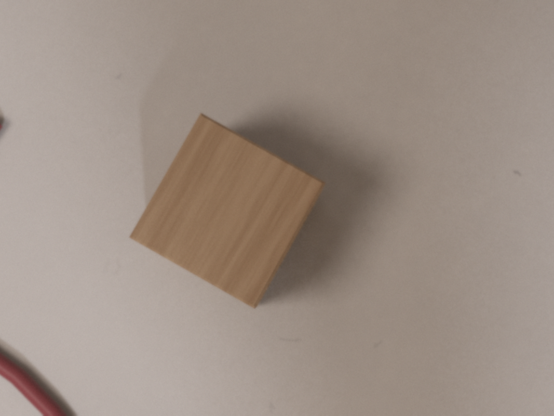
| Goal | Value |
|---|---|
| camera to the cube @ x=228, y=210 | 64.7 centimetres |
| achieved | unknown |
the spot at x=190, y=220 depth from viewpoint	24.4 centimetres
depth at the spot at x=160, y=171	28.3 centimetres
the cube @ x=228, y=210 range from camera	24.4 centimetres
